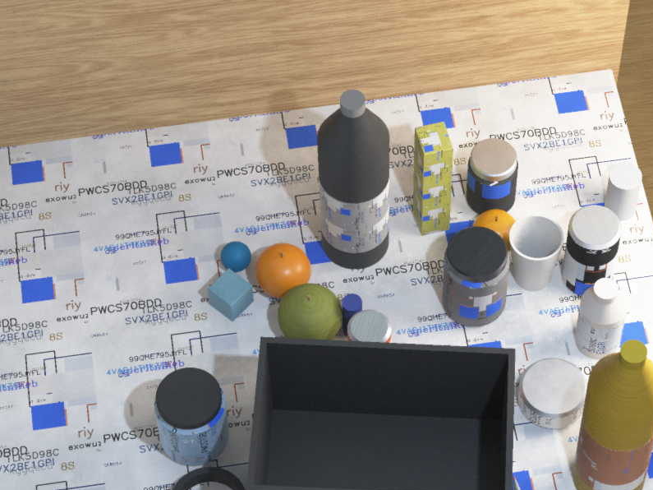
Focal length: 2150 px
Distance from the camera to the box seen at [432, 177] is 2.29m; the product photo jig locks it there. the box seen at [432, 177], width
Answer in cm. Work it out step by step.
Depth ≈ 229.0 cm (as stated)
Opposite edges: (414, 178), (451, 179)
Size in the image = √((451 - 414)² + (179 - 178)²) = 37 px
Actual size = depth × size in the image / focal length = 229.0 × 37 / 2150 = 3.9 cm
